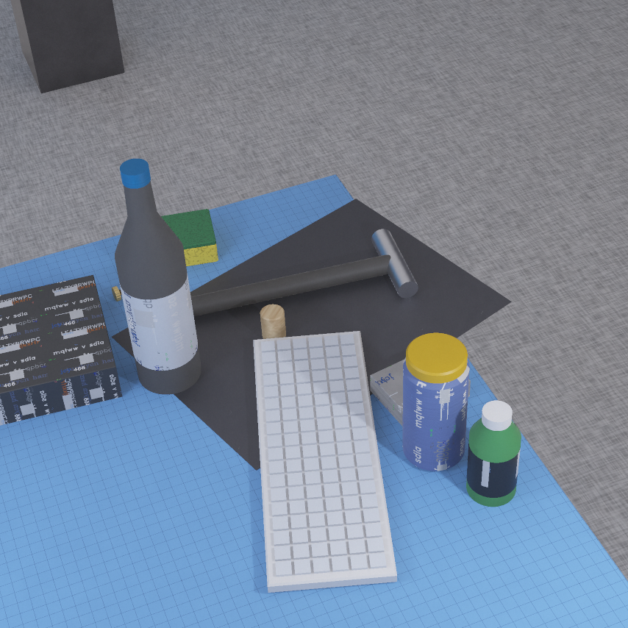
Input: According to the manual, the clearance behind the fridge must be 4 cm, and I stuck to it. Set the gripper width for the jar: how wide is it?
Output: Roughly 7 cm.
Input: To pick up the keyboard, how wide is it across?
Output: Maybe 13 cm.
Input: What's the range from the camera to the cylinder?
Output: I'd estimate 150 cm.
